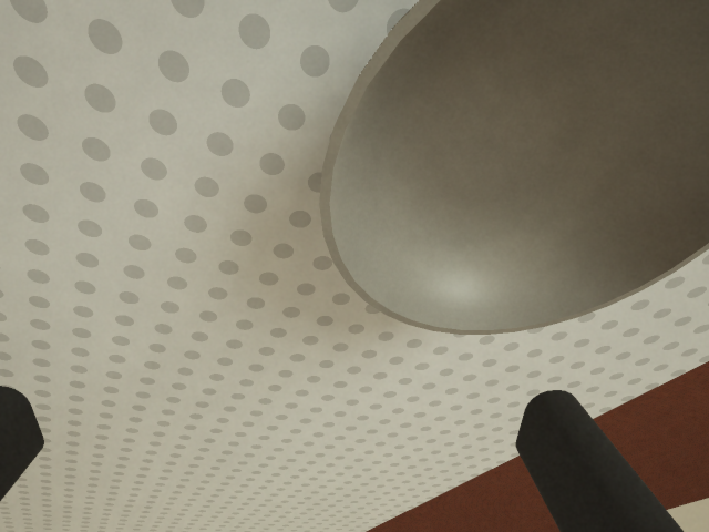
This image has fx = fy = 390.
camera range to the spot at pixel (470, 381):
27.8 cm
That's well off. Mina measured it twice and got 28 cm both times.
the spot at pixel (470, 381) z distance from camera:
28 cm
